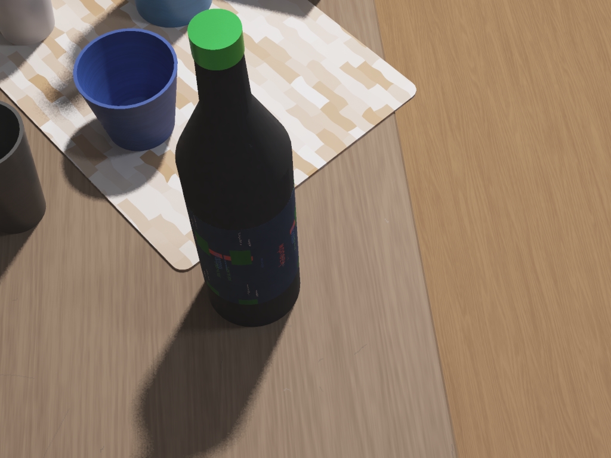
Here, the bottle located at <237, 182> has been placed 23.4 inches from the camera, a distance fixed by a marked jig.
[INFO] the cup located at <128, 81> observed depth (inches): 33.9
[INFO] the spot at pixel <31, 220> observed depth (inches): 31.7
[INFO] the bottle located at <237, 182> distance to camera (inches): 23.4
